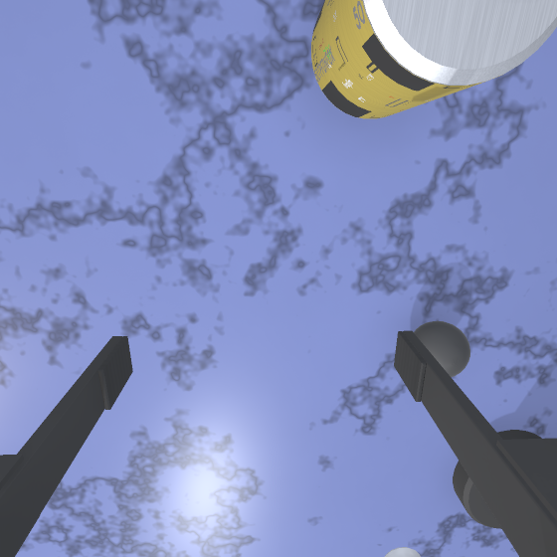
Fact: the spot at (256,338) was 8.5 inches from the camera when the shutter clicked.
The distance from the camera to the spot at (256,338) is 8.5 inches.
